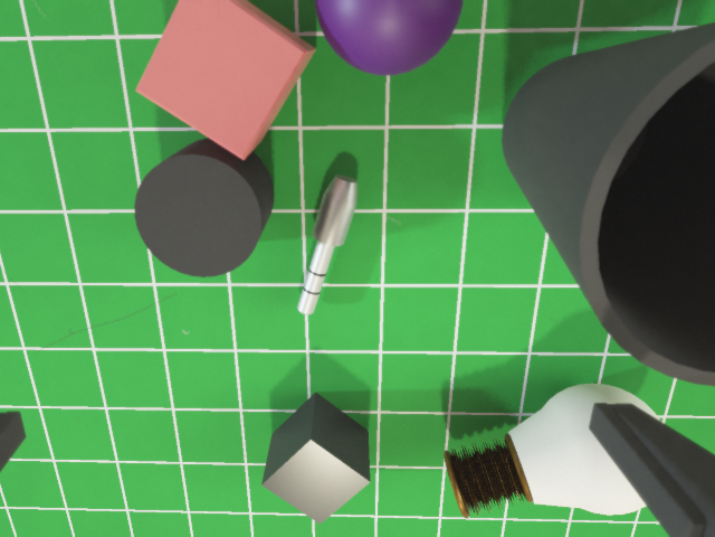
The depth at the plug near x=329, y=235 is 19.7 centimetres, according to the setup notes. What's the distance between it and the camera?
That's 19.7 centimetres.

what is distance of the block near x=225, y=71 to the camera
15.2 centimetres from the camera.

